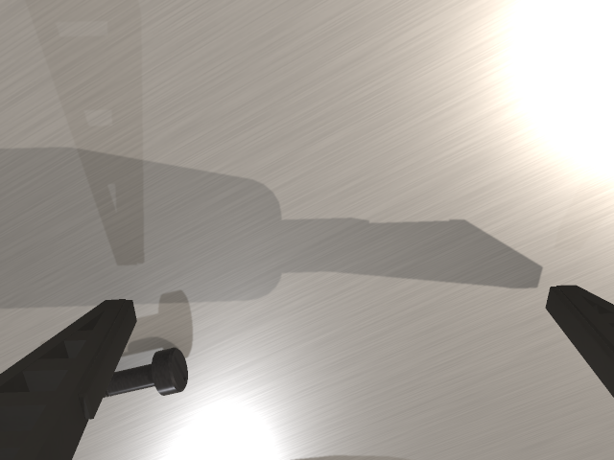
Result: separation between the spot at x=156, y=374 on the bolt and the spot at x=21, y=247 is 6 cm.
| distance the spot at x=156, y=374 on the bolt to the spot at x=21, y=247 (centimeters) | 6 |
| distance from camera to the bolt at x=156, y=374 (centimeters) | 17 |
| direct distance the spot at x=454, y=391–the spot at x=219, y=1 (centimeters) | 16 |
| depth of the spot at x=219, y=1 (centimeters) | 13 |
